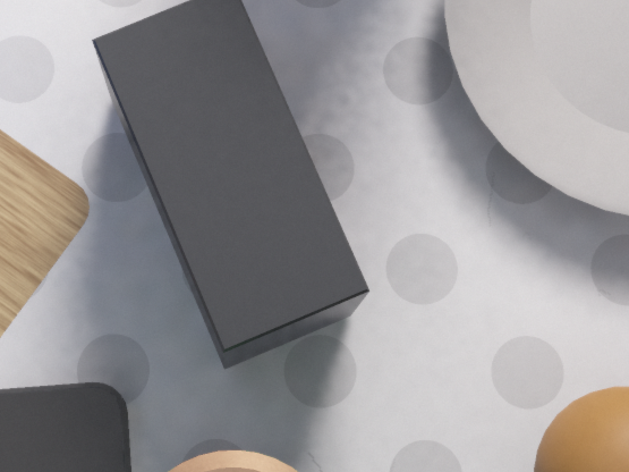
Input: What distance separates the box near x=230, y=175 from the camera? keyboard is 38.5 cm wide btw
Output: 42.8 cm
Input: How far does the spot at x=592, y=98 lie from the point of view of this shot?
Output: 50.7 cm
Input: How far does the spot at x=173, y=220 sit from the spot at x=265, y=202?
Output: 2.7 cm
